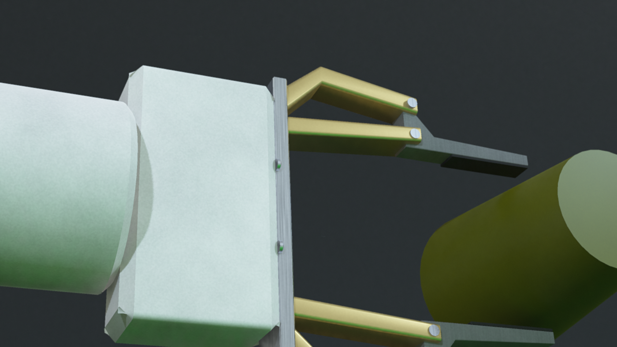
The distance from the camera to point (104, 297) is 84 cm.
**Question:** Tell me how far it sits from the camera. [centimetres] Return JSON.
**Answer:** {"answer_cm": 84}

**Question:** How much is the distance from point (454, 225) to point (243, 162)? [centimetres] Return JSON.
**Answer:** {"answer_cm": 12.2}

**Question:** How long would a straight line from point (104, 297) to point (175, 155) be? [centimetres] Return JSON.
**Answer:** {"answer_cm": 49.5}

